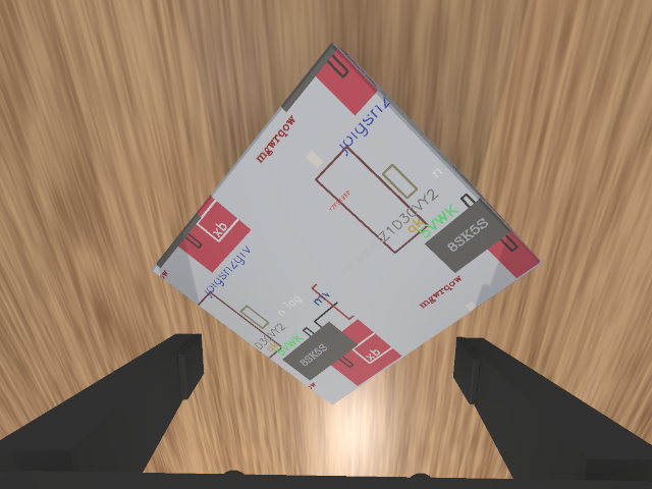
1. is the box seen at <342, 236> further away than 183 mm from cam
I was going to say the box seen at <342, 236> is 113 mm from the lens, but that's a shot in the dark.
no
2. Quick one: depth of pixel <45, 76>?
approx. 185 mm
